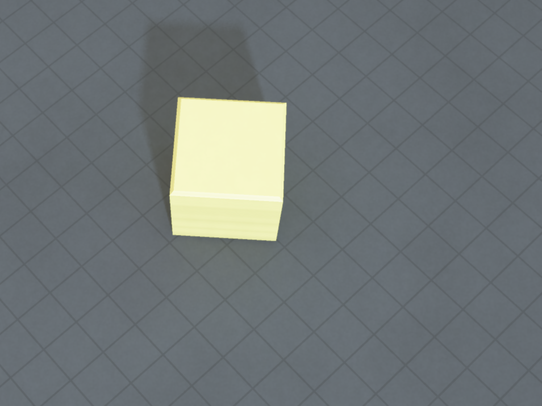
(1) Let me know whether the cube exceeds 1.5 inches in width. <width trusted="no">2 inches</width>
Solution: No.
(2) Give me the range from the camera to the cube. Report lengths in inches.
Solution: ~9.3 inches.
